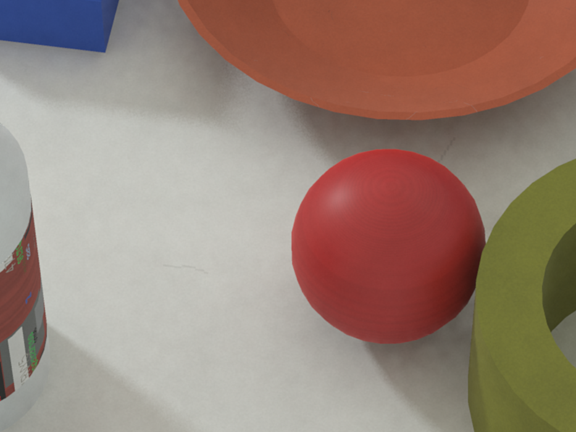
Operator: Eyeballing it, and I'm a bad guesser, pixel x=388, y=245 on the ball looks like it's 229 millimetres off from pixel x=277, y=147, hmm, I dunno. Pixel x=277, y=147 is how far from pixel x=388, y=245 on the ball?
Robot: About 97 millimetres.
